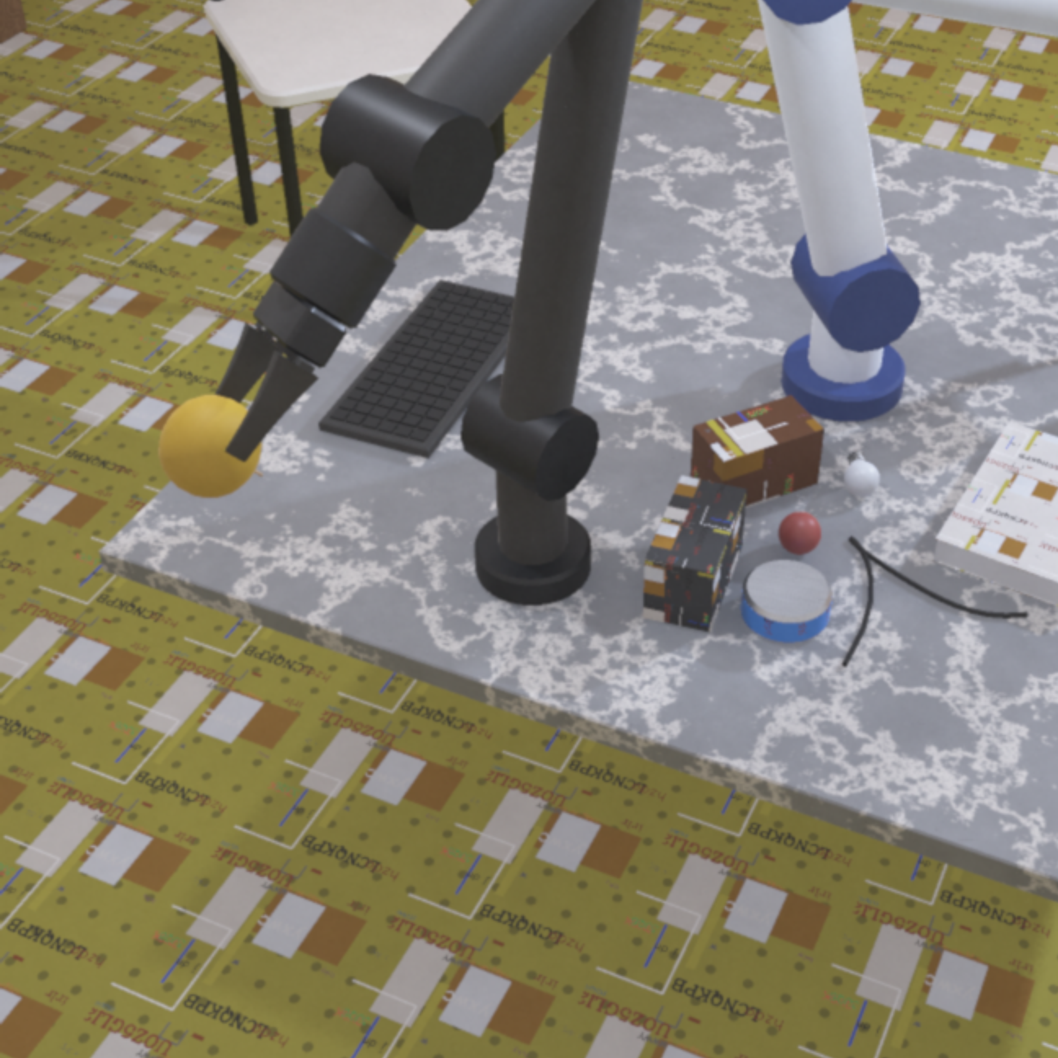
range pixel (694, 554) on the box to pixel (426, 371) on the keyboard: 0.47 m
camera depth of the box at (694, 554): 1.54 m
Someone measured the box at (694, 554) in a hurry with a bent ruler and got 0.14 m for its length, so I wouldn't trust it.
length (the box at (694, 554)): 0.15 m
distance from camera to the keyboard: 1.85 m
